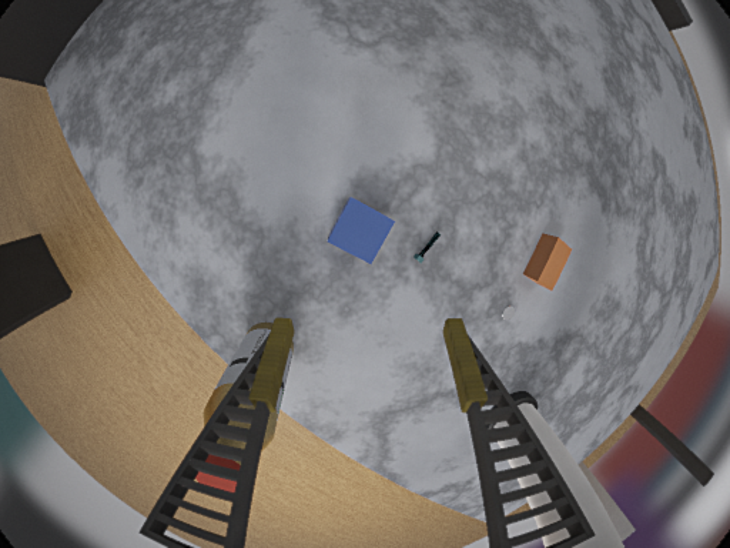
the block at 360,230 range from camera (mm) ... 214
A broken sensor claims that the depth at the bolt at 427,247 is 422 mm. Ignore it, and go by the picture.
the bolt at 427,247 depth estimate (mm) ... 257
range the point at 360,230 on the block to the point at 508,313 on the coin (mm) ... 205
